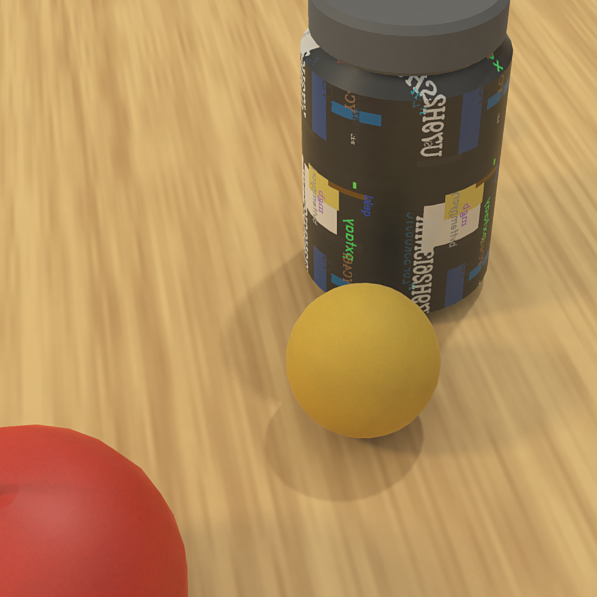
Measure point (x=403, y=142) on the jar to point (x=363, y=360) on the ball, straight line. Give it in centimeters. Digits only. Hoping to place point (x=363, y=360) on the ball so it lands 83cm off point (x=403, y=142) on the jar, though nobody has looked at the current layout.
6.3
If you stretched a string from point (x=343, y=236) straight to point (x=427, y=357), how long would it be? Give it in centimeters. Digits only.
5.6
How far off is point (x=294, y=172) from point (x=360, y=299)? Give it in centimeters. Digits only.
13.3
